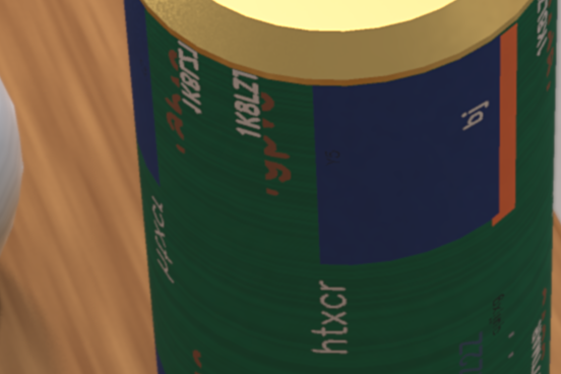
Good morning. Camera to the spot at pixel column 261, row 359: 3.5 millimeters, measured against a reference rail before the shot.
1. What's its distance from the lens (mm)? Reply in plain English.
I think there's been a mix-up: it looks like 515 millimeters, not 3.5 millimeters.
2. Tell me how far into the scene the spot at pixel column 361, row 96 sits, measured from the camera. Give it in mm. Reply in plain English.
Approximately 475 millimeters.
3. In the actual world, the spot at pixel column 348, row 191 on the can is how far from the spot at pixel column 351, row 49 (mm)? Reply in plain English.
Close to 22 millimeters.
